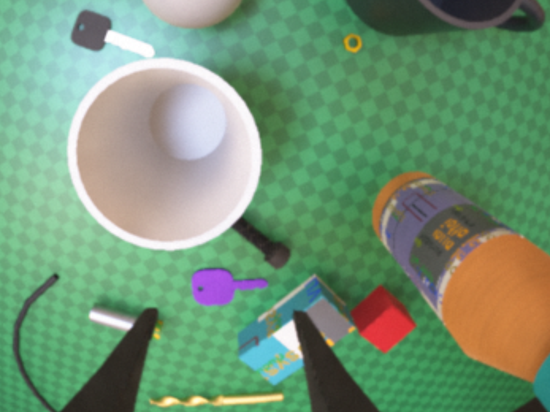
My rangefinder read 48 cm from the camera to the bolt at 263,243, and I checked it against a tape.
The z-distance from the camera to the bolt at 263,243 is 48 cm.
